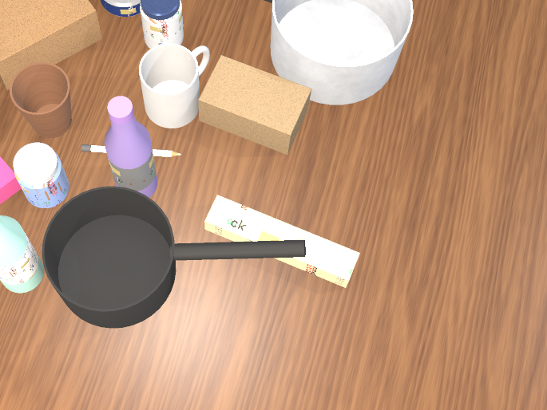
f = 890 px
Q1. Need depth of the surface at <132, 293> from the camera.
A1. 120.2 cm

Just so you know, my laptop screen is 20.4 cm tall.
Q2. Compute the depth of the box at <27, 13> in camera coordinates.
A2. 127.4 cm

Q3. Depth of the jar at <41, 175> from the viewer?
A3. 116.1 cm

